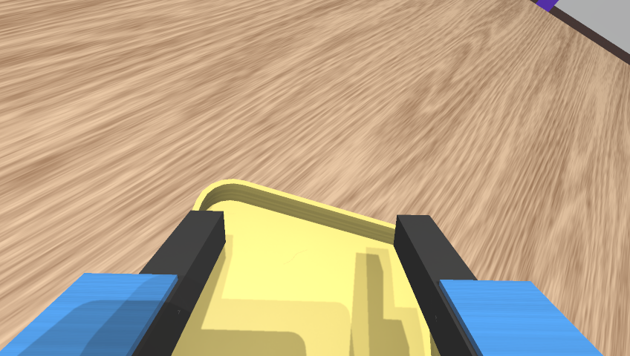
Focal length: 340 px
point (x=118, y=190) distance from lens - 139 millimeters
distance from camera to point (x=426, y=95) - 249 millimeters
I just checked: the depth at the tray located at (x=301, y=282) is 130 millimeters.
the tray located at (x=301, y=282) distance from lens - 130 millimeters
